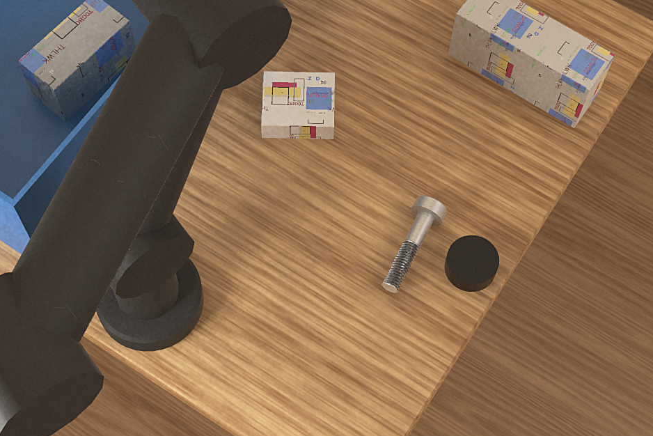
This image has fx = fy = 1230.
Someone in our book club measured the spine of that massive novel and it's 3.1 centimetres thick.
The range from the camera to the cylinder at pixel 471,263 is 134.3 centimetres.
